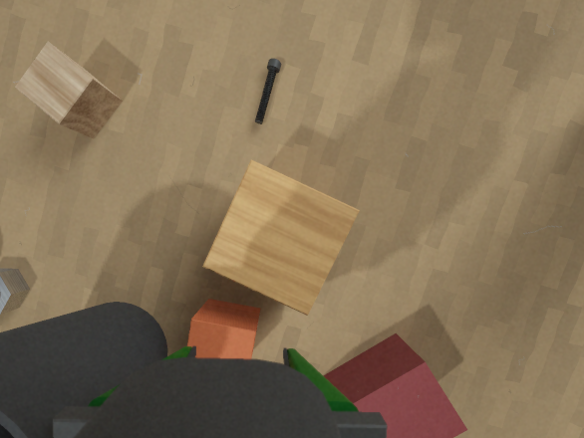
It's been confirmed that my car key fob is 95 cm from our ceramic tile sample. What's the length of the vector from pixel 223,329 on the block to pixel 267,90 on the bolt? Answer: 14 cm
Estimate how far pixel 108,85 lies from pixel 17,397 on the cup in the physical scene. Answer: 17 cm
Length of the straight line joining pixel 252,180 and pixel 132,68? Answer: 12 cm
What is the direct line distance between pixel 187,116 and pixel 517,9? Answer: 20 cm
